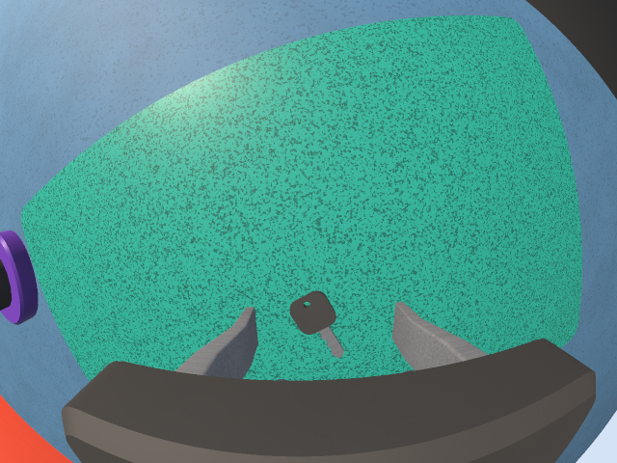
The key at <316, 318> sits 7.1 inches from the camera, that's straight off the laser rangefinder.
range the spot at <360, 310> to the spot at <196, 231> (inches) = 5.1
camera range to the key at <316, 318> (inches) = 7.1
